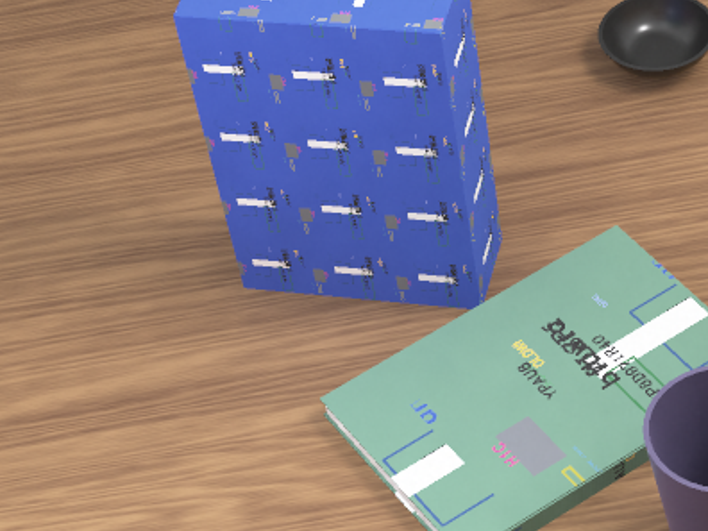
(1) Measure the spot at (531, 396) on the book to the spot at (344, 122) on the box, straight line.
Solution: Looks like 0.19 m.
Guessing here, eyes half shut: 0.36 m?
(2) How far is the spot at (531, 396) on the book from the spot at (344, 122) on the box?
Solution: My estimate is 0.19 m.
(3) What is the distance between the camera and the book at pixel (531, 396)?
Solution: 1.31 m from the camera.
